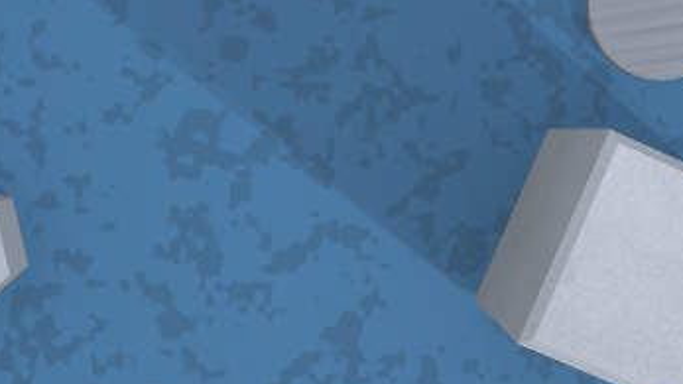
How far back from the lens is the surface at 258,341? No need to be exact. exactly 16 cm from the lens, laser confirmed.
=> 16 cm
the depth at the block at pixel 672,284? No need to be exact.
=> roughly 13 cm
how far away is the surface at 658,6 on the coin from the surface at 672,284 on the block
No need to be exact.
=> roughly 5 cm
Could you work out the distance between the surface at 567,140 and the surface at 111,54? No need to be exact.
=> roughly 7 cm
